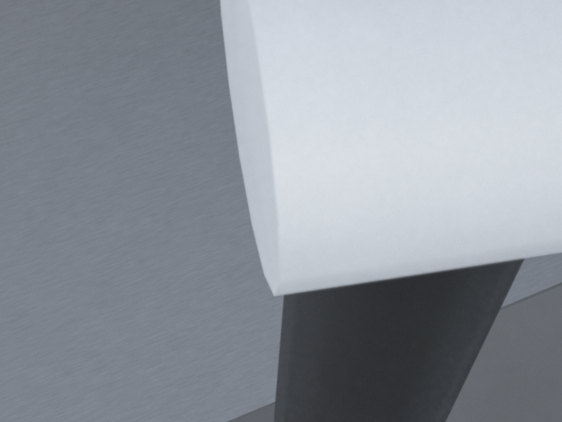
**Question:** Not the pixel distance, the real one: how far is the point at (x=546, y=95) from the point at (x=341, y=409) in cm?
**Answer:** 12.9

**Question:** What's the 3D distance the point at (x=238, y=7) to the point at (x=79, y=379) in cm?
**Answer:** 142.2

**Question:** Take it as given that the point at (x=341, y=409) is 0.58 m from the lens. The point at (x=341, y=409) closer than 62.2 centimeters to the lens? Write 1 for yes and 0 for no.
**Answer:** 1

